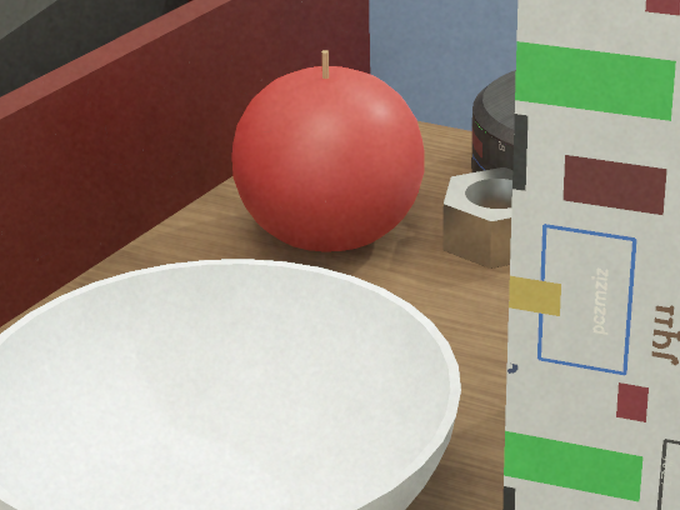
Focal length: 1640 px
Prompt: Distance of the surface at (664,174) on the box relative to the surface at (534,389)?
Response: 2.6 inches

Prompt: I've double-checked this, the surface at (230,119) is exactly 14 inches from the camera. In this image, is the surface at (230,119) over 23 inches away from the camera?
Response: no

